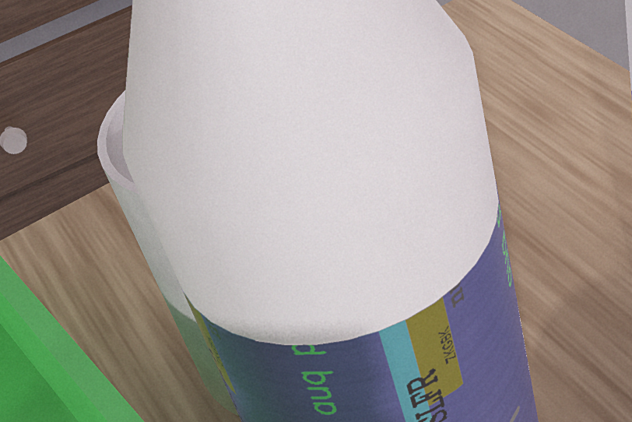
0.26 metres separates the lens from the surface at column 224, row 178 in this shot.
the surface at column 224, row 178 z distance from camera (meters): 0.26
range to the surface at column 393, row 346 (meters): 0.29
